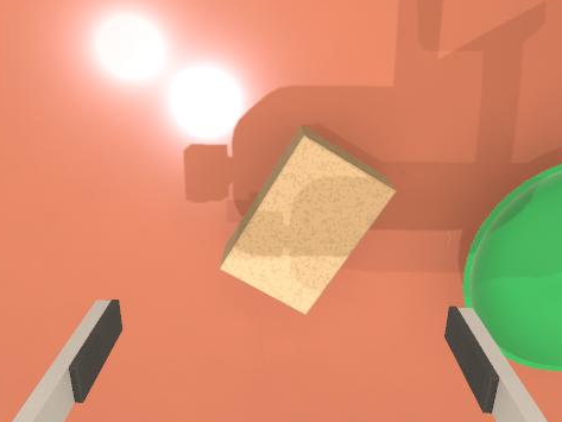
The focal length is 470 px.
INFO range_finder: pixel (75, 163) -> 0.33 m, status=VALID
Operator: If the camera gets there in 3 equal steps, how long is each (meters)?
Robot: 0.11 m
